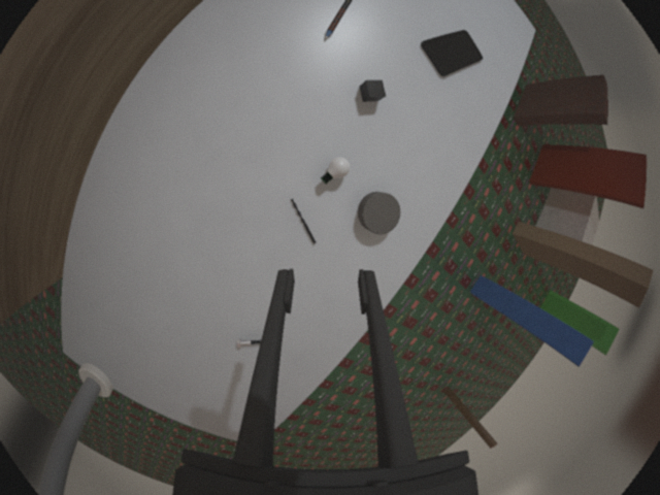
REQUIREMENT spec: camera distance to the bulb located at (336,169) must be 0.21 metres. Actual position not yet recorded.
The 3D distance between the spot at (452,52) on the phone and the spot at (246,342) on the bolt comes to 0.592 metres.
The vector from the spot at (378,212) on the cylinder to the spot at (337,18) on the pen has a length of 0.295 metres.
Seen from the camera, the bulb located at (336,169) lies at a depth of 0.276 metres.
